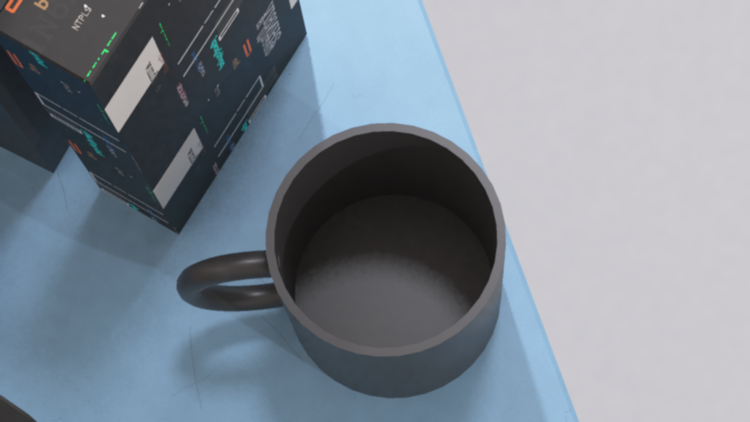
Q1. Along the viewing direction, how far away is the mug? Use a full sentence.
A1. Relative to the camera, the mug sits at a depth of 0.775 m.

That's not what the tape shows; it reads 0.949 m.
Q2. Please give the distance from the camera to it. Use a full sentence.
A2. The z-distance from the camera to the mug is 0.949 m.

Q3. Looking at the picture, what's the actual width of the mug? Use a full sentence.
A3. In reality, the mug is 0.117 m wide.

